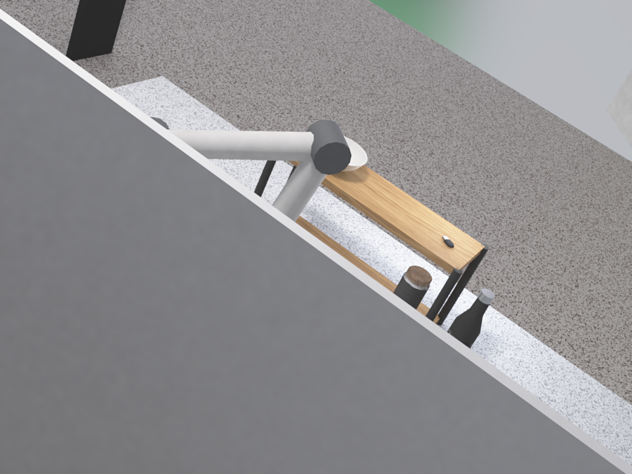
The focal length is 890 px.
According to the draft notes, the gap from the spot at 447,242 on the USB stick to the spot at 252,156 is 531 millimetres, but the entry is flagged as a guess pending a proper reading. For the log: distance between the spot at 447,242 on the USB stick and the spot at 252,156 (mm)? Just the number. 460
